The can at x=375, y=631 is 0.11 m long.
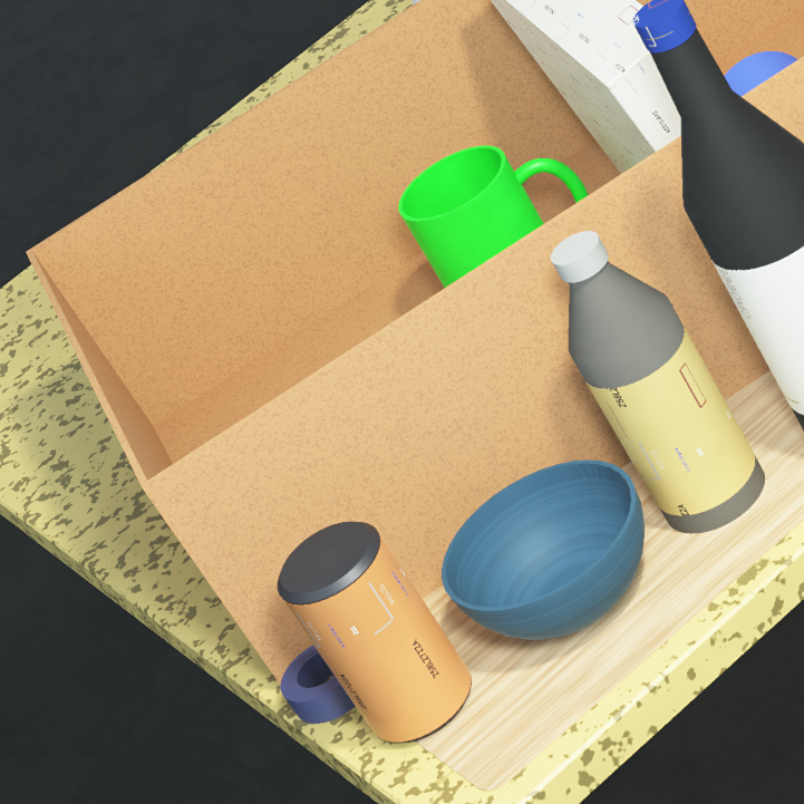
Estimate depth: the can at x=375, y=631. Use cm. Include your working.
Actual size ≈ 11.0 cm (your figure)
Edge pixels: (310, 535), (439, 729)
Apparent size = √((439 - 310)² + (729 - 535)²) = 233 px
Focal length ≈ 2860 px
Distance = focal length × actual size / apparent size = 2860 × 11.0 / 233 = 135.0 cm
